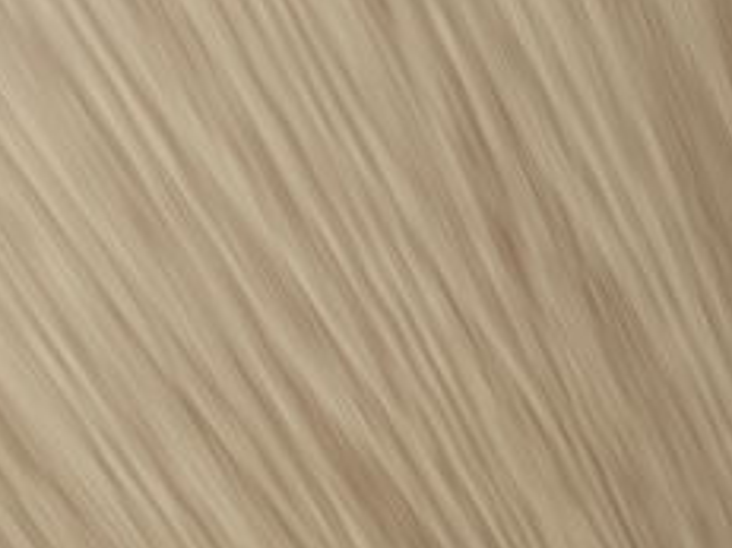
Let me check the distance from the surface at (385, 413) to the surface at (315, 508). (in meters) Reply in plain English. approx 0.031m
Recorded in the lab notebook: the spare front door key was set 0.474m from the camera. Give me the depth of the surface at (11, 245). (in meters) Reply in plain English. Its depth is about 0.203m.
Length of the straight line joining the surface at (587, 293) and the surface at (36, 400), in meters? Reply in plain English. ~0.159m
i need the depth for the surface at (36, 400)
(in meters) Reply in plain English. About 0.209m.
